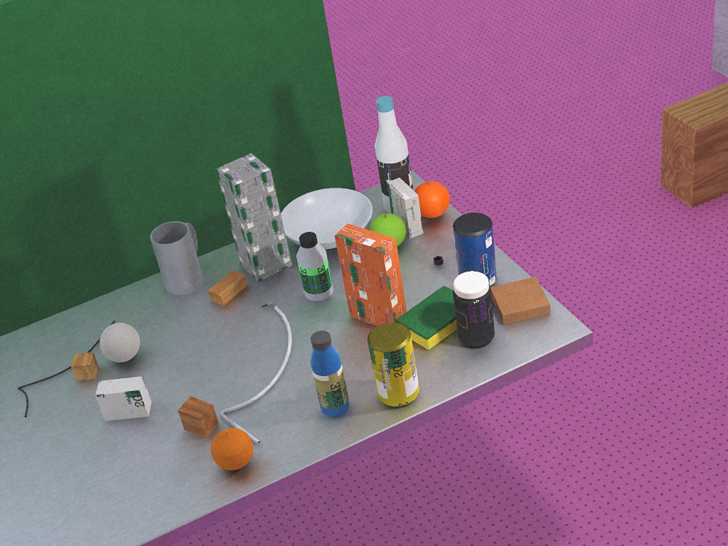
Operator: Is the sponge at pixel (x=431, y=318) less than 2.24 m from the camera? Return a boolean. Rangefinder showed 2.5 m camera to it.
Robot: false
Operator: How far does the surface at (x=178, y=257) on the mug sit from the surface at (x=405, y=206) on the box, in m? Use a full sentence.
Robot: Going straight from the surface at (x=405, y=206) on the box to the surface at (x=178, y=257) on the mug covers 0.54 m.
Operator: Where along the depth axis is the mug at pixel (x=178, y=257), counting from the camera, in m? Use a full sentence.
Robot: The mug at pixel (x=178, y=257) sits 2.69 m from the camera.
